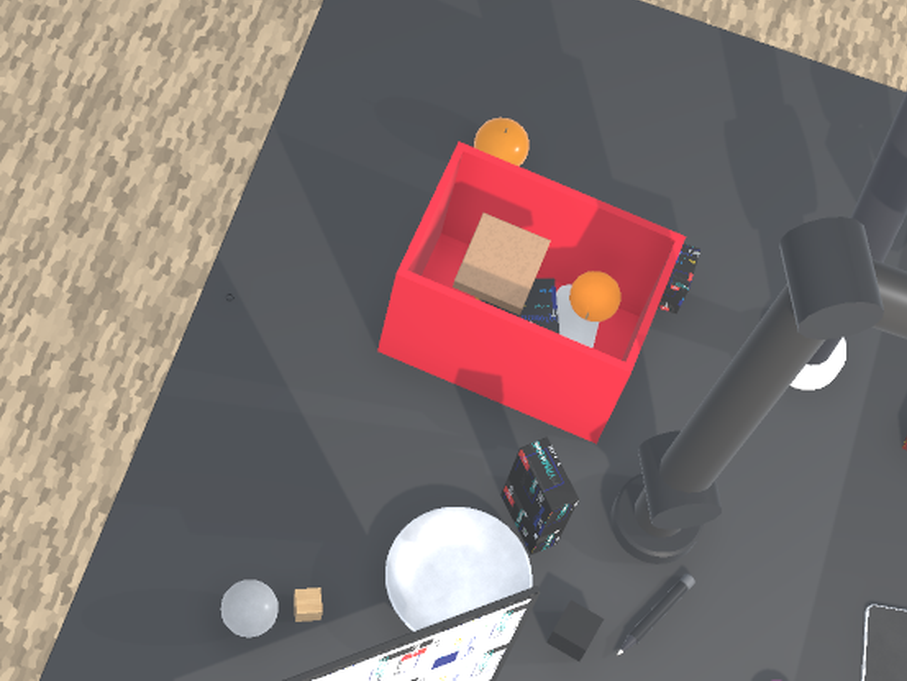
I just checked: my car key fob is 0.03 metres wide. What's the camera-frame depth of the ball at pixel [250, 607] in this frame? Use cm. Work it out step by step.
True size ≈ 6.4 cm
Edge pixels: (222, 607), (278, 607)
Size in the image = 278 − 222 = 56 px
Focal length ≈ 2280 px
Distance from the camera = focal length × true size ÷ size in the image = 2280 × 6.4 ÷ 56 = 260.6 cm
